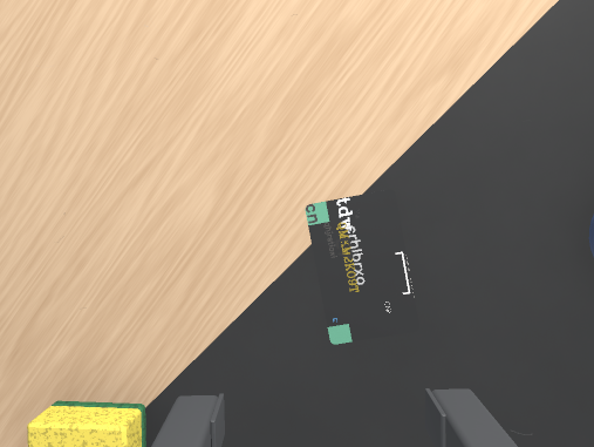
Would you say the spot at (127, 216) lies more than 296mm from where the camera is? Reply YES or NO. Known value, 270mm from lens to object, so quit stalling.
NO

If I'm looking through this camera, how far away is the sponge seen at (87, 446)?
255mm

